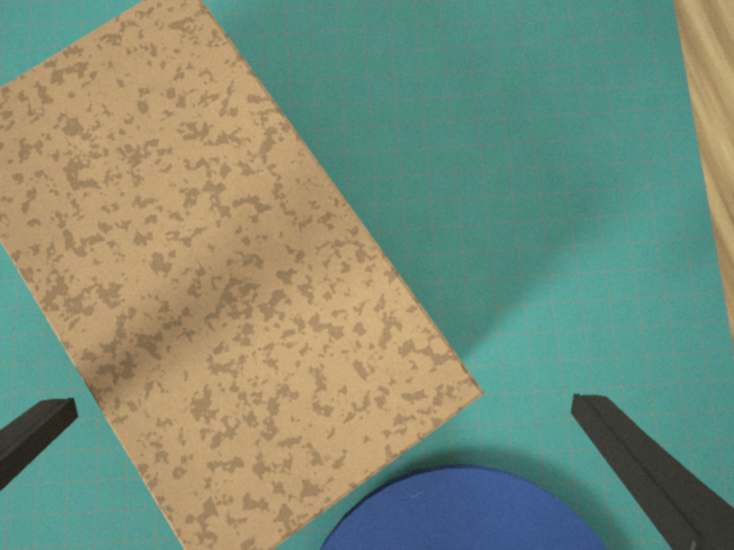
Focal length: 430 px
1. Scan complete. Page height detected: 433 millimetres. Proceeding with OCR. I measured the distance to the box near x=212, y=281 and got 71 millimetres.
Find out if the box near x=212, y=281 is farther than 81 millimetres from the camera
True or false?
false
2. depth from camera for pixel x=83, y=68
76 millimetres
